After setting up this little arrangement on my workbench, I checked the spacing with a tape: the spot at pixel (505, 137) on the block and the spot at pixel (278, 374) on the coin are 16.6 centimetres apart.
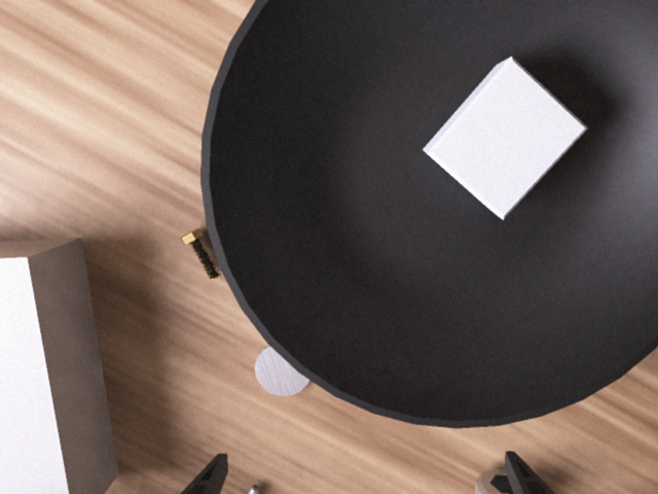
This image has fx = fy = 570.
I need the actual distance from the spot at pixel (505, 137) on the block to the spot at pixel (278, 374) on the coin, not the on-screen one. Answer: 16.6 centimetres
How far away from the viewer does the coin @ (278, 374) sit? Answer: ~30.3 centimetres
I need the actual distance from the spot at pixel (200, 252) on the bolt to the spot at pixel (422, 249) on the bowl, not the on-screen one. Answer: ~11 centimetres
